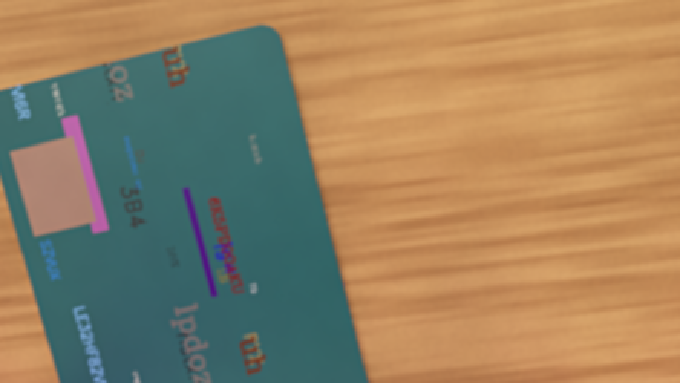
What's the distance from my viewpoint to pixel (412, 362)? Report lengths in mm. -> 121 millimetres
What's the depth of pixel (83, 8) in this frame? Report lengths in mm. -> 123 millimetres
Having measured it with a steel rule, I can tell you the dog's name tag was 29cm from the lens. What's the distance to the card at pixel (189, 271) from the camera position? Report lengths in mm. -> 122 millimetres
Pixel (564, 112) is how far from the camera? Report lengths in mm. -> 117 millimetres
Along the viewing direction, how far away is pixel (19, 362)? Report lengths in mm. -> 127 millimetres
